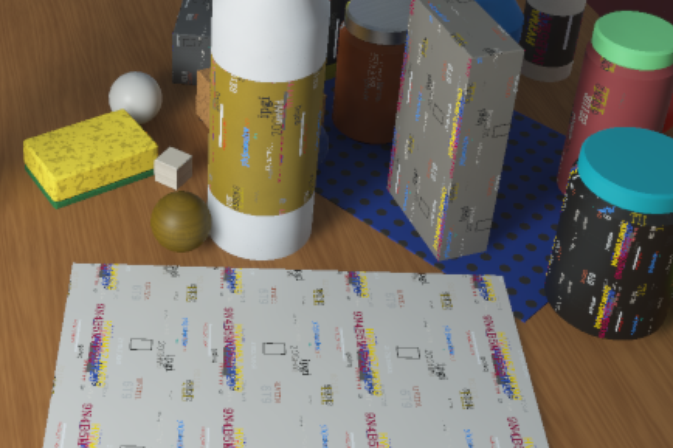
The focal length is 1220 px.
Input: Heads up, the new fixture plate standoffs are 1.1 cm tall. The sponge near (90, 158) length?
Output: 9.3 cm
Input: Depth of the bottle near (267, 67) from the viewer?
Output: 76.3 cm
